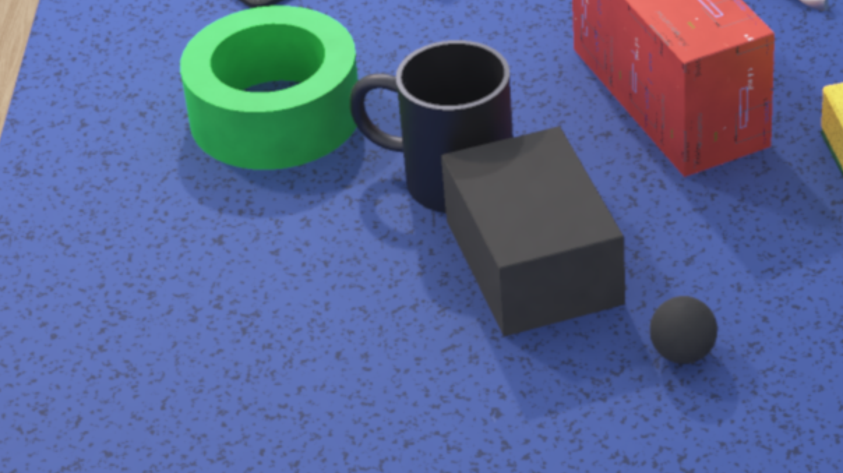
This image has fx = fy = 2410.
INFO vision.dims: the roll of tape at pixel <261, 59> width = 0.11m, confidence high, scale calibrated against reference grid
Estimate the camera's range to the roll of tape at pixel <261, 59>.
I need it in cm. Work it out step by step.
Actual size = 11.0 cm (your figure)
Endpoints: (185, 102), (356, 73)
Apparent size = sqrt((356 - 185)^2 + (102 - 73)^2) = 173 px
Depth = focal length * actual size / apparent size = 2410 * 11.0 / 173 = 153.2 cm
